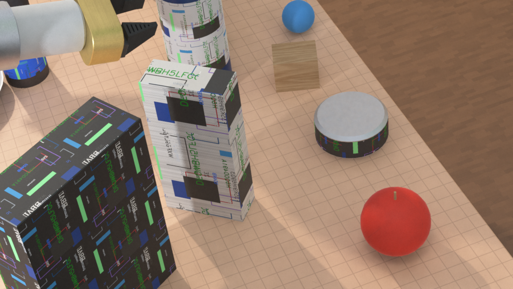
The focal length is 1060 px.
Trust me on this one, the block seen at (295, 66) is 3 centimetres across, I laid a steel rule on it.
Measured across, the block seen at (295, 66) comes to 3 centimetres.
